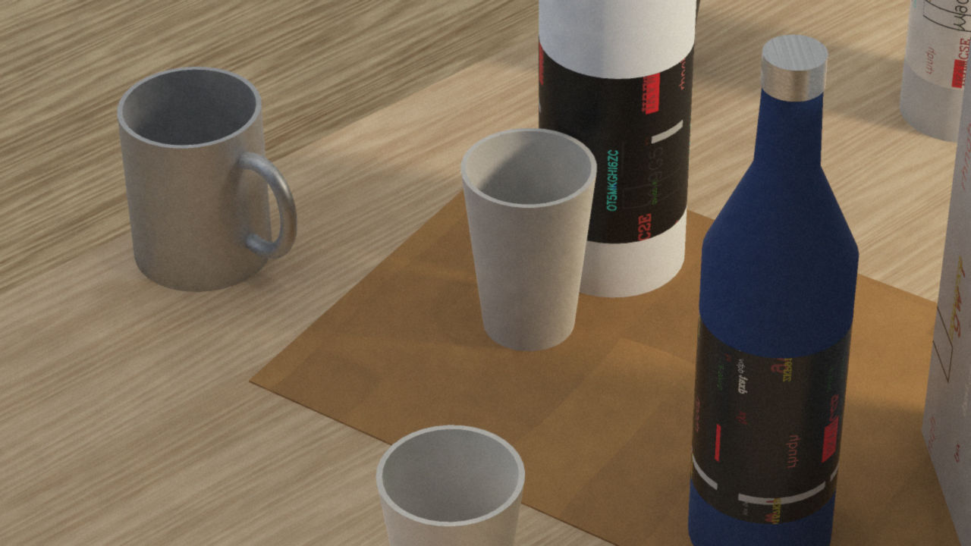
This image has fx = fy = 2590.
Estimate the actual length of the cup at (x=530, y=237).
0.13 m.

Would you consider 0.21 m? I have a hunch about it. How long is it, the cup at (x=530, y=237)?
0.13 m.

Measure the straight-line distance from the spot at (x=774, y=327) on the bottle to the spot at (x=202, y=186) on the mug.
0.4 m.

